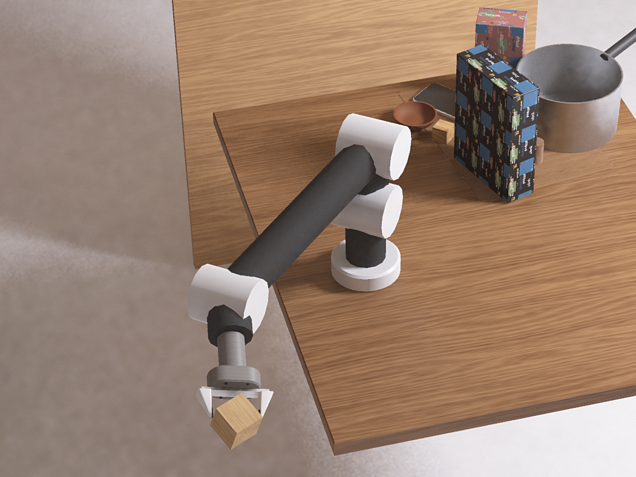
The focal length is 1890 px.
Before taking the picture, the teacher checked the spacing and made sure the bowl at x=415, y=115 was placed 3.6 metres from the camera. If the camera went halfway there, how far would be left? 1.8 metres
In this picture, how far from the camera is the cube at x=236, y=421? 2.82 metres
